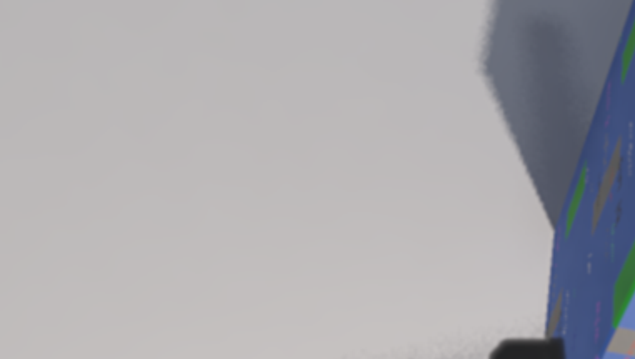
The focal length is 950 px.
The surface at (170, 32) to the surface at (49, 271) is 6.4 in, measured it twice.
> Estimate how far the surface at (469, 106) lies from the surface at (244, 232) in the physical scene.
about 4.4 in
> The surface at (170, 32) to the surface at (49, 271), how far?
6.4 in
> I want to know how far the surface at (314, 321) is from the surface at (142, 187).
about 3.6 in
